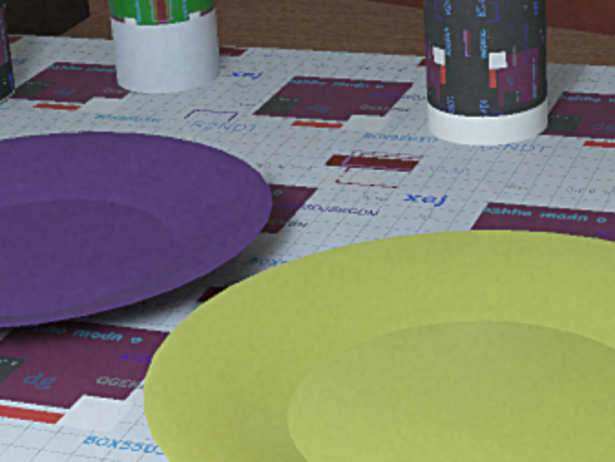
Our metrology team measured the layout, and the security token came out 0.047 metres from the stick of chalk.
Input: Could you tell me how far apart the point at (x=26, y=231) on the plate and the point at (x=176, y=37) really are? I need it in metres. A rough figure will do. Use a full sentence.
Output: Measured point to point, the point at (x=26, y=231) on the plate and the point at (x=176, y=37) are 0.21 metres apart.
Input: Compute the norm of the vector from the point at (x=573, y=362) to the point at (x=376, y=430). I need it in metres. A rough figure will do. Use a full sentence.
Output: A string stretched from the point at (x=573, y=362) to the point at (x=376, y=430) would measure 0.08 metres.
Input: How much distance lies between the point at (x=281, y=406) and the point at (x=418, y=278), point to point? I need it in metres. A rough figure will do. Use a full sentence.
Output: The 3D distance between the point at (x=281, y=406) and the point at (x=418, y=278) comes to 0.1 metres.
